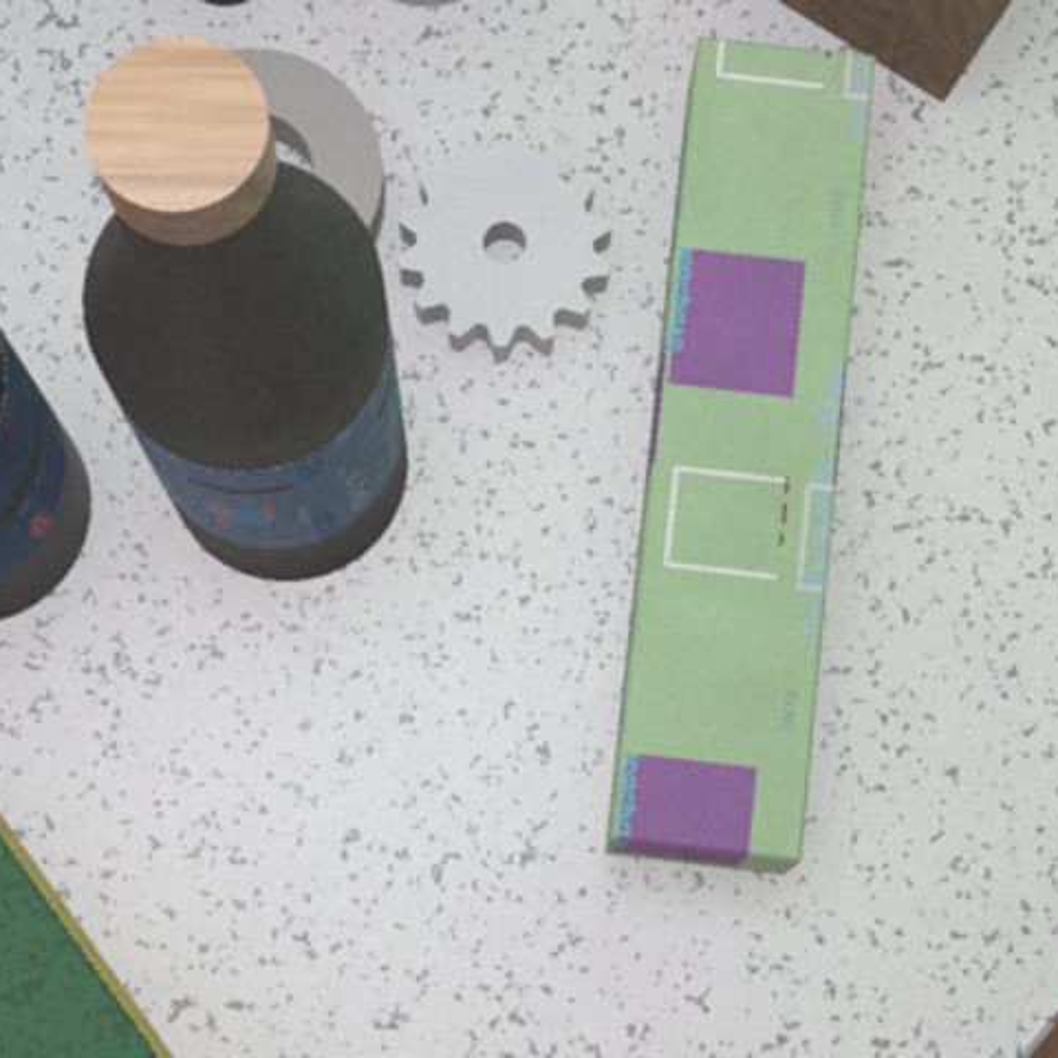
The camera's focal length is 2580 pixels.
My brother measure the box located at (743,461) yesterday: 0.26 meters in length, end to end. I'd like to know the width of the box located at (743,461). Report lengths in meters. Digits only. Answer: 0.058
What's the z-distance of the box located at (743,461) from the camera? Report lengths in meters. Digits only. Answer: 0.792
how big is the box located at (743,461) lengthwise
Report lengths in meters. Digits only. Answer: 0.26
